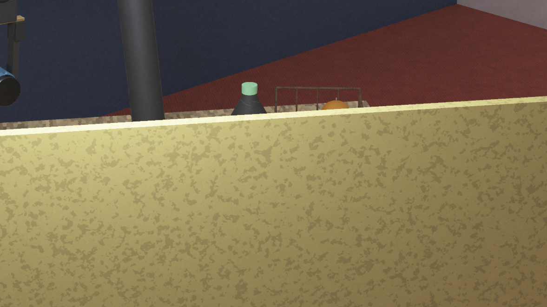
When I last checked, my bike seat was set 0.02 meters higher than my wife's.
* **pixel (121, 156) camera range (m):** 1.85
